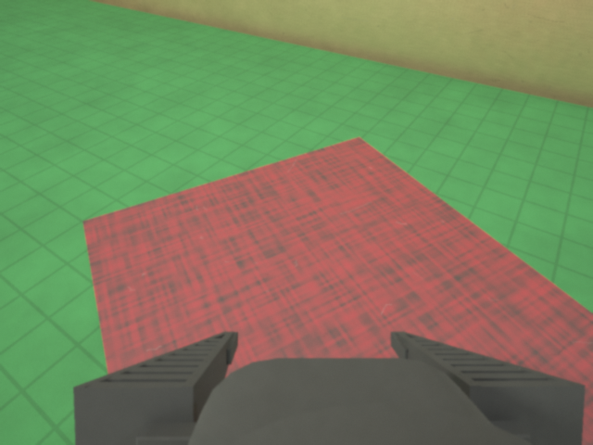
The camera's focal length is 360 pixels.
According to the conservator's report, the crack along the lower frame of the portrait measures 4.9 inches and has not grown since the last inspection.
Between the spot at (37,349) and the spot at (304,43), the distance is 23.5 inches.
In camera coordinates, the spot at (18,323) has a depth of 9.1 inches.
